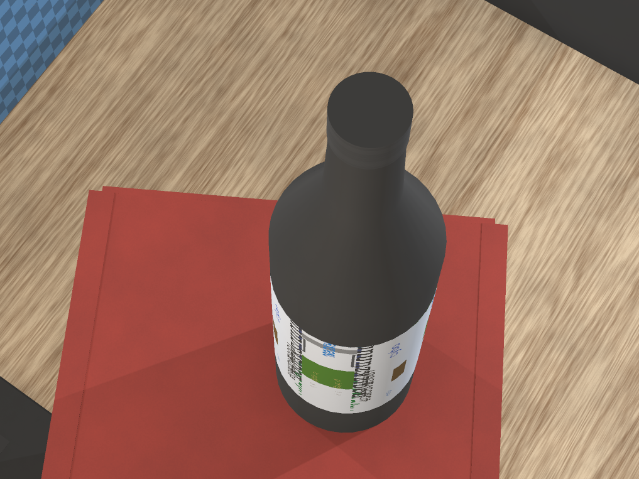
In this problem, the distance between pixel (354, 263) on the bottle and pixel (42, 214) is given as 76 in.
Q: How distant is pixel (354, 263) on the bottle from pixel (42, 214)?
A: 76 in
